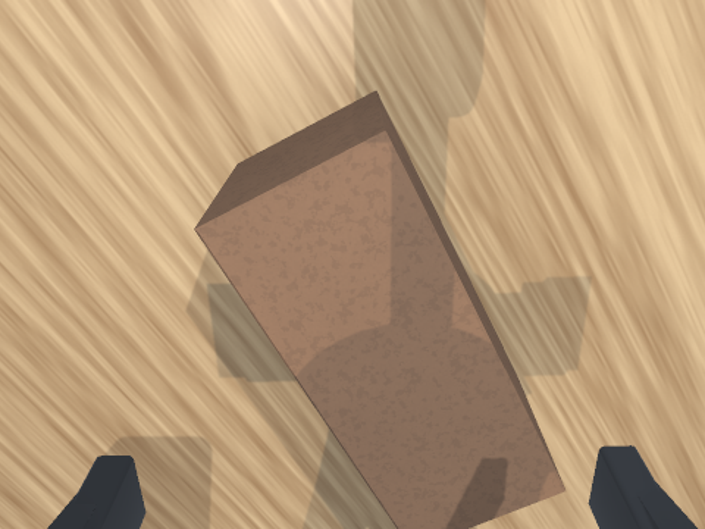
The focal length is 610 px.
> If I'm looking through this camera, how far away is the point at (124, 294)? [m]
About 0.21 meters from the camera.
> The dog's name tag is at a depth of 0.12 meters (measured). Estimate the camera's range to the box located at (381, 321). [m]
It's about 0.15 meters away.
